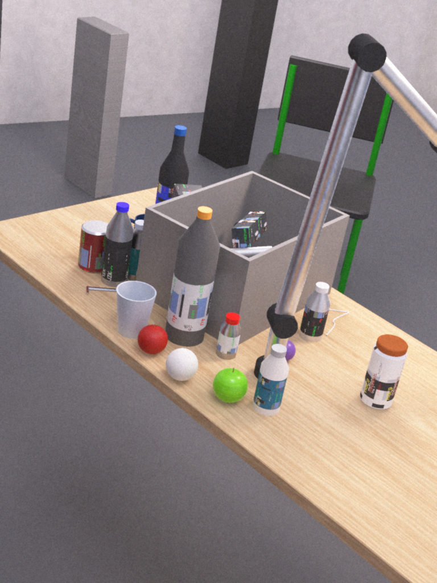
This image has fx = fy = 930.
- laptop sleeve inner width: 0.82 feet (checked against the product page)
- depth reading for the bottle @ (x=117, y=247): 7 feet.
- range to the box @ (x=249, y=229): 7 feet.
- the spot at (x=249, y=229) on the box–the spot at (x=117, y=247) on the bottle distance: 1 foot.
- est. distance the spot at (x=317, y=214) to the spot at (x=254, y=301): 1 foot.
